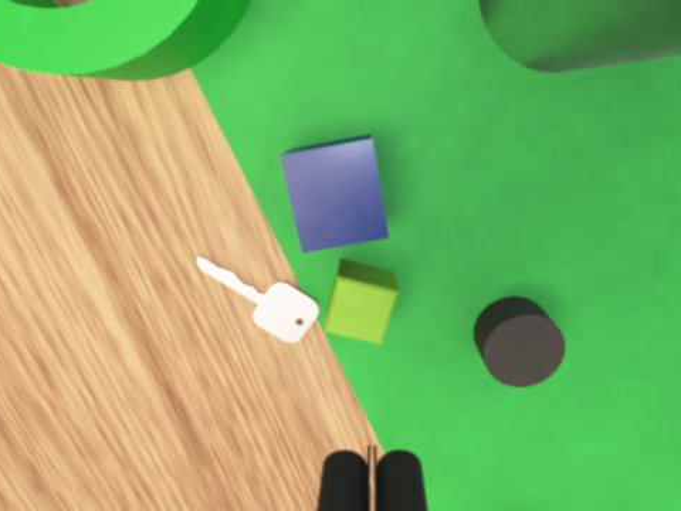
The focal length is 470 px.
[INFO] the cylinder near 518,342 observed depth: 202mm
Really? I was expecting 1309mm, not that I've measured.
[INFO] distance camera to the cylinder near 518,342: 202mm
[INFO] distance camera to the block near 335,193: 179mm
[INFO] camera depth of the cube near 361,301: 193mm
